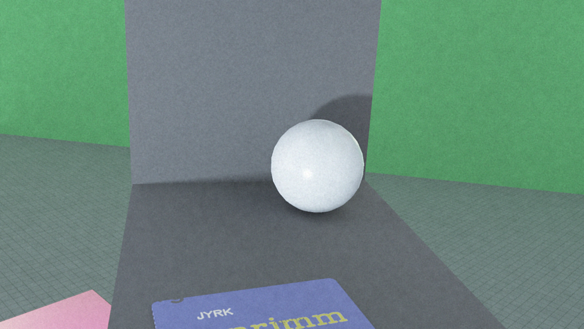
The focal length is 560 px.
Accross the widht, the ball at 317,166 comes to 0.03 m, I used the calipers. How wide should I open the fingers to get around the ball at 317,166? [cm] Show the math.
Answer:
Real size = 3.0 cm (your figure)
There's nothing to calculate: the width is 3.0 cm.
